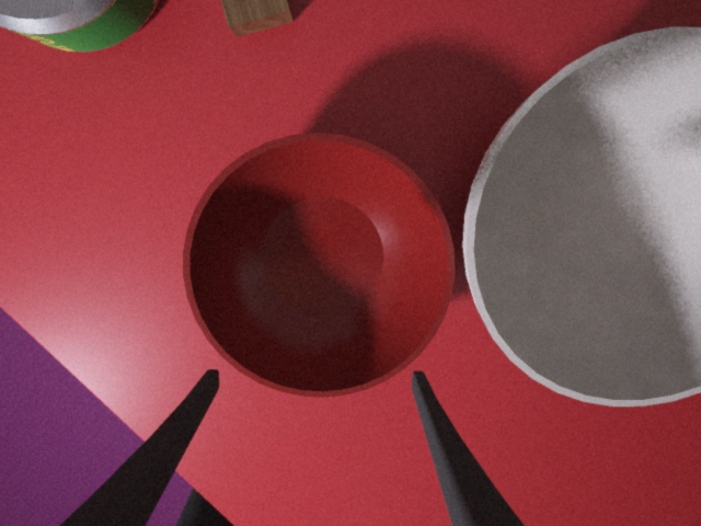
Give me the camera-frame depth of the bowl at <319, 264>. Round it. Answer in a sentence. Relative to the camera, the bowl at <319, 264> sits at a depth of 0.22 m.
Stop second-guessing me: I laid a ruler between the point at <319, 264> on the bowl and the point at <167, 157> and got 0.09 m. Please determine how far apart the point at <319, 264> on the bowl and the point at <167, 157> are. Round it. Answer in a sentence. Taking depth into account, the point at <319, 264> on the bowl and the point at <167, 157> are 0.09 m apart.
